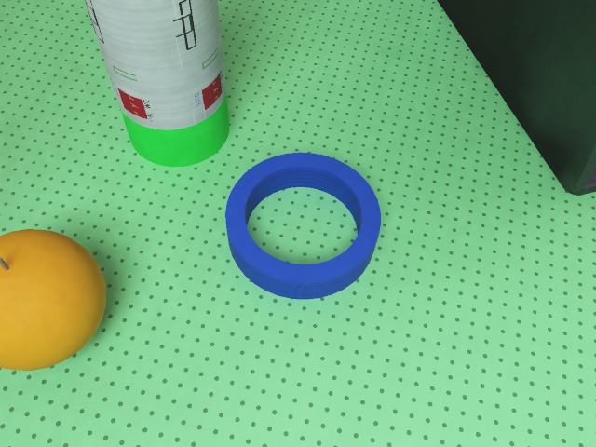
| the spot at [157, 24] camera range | 0.307m |
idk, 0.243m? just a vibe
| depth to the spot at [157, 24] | 0.307m |
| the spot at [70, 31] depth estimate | 0.486m |
